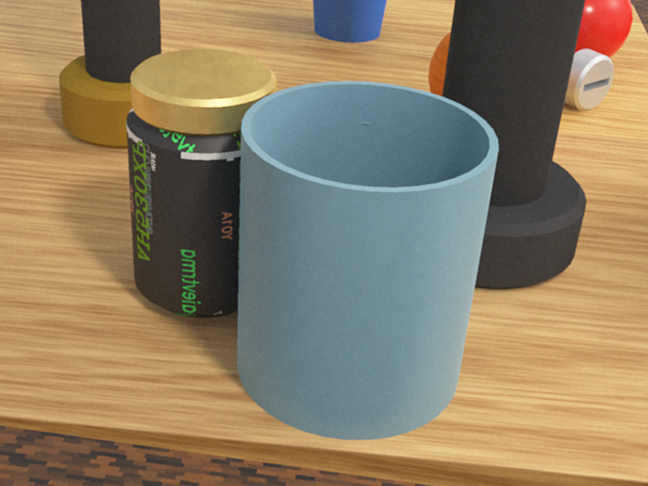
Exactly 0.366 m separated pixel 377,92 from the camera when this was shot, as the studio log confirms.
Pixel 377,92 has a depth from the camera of 0.366 m.
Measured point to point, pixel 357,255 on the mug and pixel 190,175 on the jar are 0.089 m apart.
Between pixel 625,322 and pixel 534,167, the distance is 0.079 m.
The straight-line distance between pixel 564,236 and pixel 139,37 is 0.252 m.
